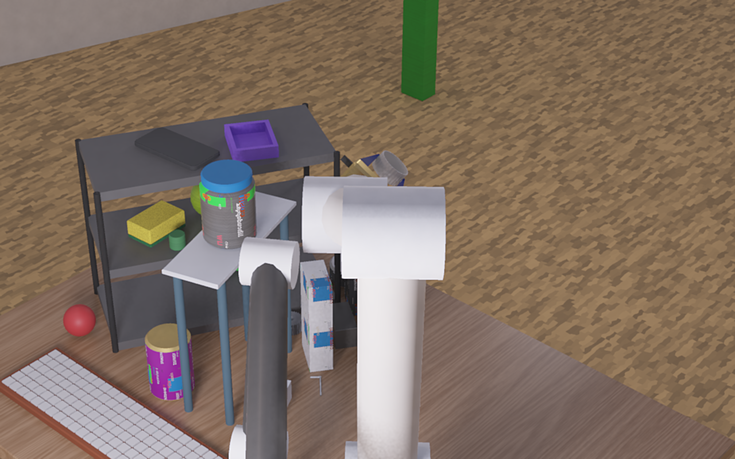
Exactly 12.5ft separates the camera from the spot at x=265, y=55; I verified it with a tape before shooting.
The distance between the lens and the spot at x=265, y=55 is 12.5ft.
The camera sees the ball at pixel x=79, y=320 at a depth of 6ft.
